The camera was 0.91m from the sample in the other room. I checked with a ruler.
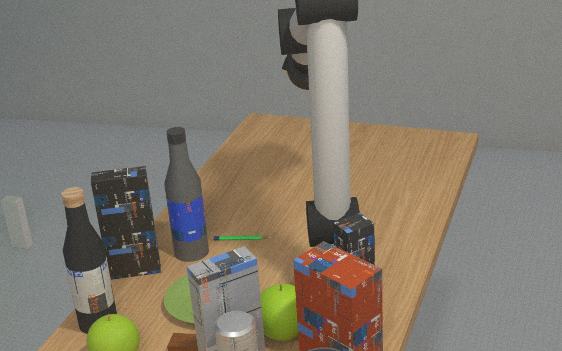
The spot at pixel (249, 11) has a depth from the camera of 3.76m.
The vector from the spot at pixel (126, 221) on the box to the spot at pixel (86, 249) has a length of 0.15m.
